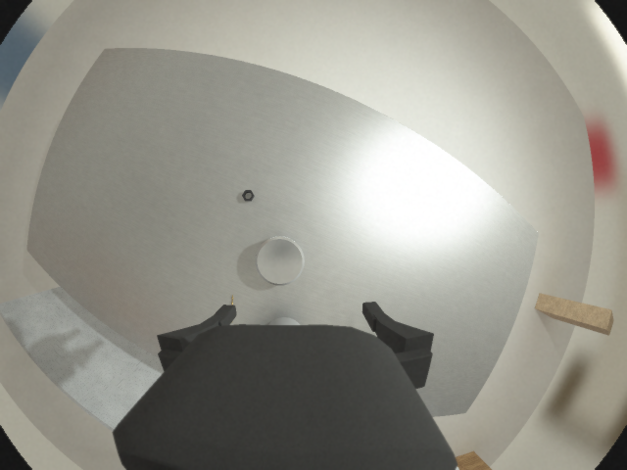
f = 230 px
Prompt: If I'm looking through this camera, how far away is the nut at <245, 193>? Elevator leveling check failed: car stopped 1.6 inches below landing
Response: 15.6 inches

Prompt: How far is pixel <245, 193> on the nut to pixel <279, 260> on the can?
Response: 5.4 inches

